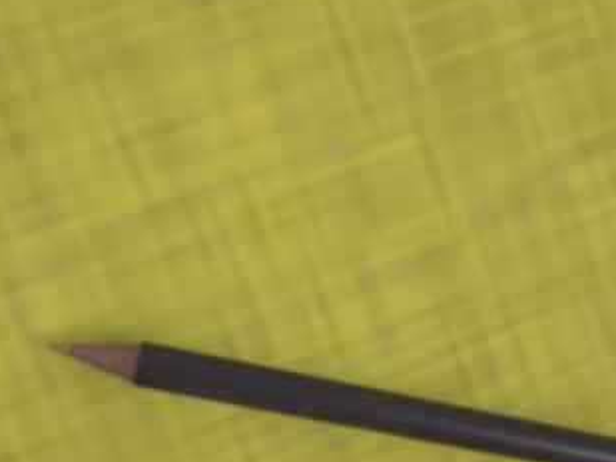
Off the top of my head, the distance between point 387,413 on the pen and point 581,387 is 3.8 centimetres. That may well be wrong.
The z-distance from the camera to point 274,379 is 14.2 centimetres.
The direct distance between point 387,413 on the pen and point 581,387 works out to 5 centimetres.
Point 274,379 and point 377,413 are 2.2 centimetres apart.
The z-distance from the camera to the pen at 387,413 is 14.5 centimetres.
